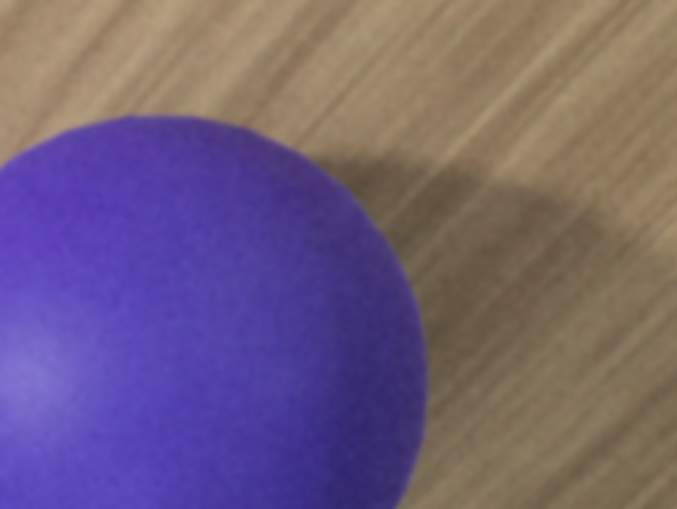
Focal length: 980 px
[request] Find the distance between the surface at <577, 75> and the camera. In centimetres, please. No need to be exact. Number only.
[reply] 16
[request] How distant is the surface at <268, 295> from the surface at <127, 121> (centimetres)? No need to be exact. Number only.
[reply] 3
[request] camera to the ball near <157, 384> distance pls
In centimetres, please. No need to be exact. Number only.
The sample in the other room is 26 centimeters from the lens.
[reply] 9
